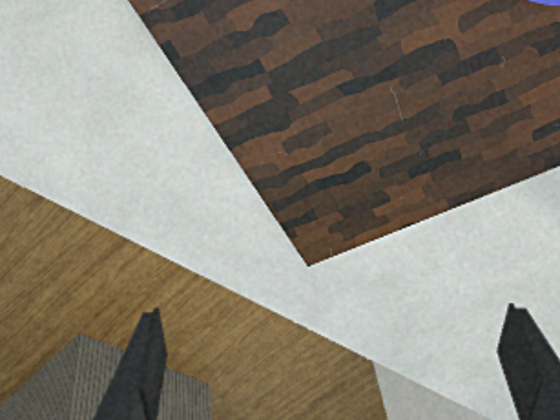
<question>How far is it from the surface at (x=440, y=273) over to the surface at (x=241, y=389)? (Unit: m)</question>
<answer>roughly 1.684 m</answer>
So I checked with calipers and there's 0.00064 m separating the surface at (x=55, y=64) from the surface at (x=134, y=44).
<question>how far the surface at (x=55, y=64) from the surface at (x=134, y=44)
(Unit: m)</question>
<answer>That 0.00064 m doesn't fit this picture. I'd estimate 0.041 m.</answer>
